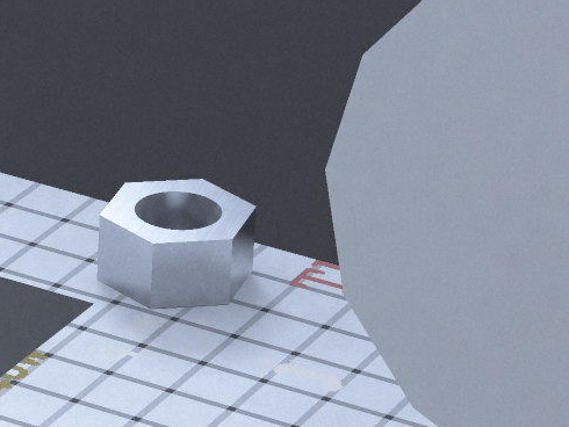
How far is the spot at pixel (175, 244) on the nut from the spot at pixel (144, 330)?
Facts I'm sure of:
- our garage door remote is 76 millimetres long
21 millimetres.
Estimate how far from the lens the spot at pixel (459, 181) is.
676 millimetres.
